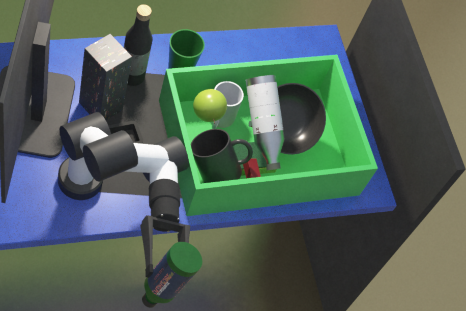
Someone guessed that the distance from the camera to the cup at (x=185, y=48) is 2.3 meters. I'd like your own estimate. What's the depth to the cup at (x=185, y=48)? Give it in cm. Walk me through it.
Physical size ≈ 8.0 cm
Opposite edges: (169, 48), (203, 48)
Size in pixels = 203 − 169 = 34 px
Focal length ≈ 920 px
Distance = focal length × physical size / size in pixels = 920 × 8.0 / 34 = 216.5 cm
